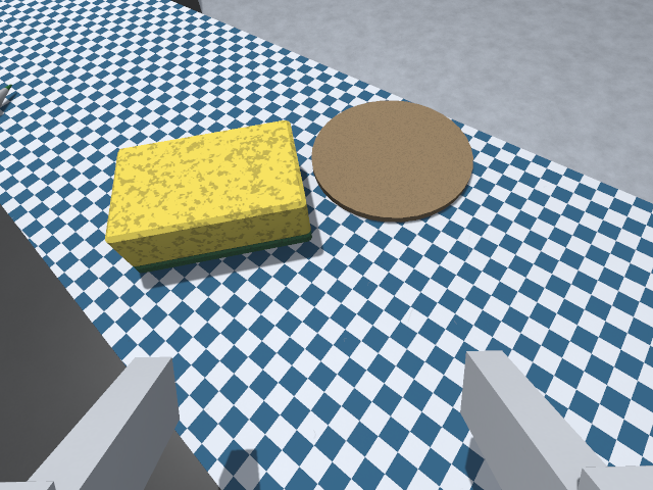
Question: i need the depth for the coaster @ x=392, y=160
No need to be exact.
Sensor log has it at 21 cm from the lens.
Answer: 21 cm

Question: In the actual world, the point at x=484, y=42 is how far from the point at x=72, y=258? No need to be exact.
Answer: 181 cm

